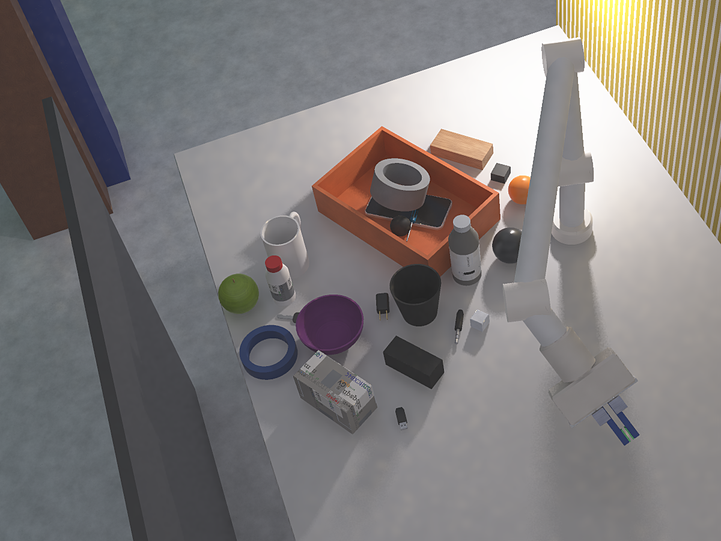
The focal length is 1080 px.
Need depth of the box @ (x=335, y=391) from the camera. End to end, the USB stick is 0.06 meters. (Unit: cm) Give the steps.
Real size ≈ 14.1 cm
Edges: (301, 367), (370, 415)
Size in the image = √((370 − 301)² + (415 − 367)²) = 84 px
Distance from the camera = focal length × real size ÷ size in the image = 1080 × 14.1 ÷ 84 = 181.3 cm
